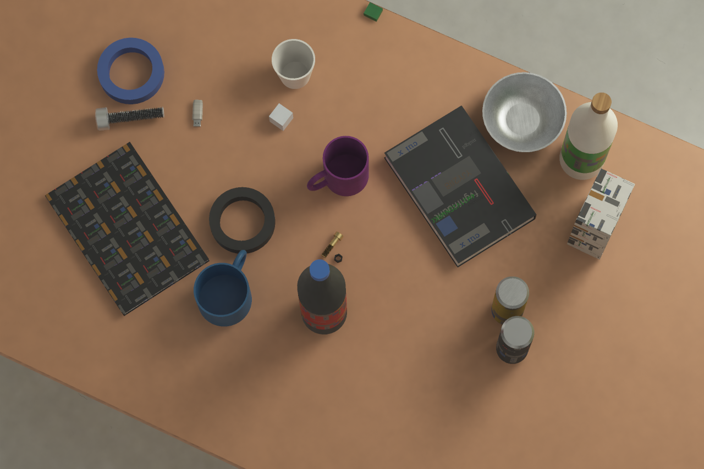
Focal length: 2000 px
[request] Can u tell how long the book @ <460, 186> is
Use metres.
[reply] 0.23 m
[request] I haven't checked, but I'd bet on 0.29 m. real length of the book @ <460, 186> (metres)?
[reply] 0.23 m
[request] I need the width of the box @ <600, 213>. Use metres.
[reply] 0.06 m
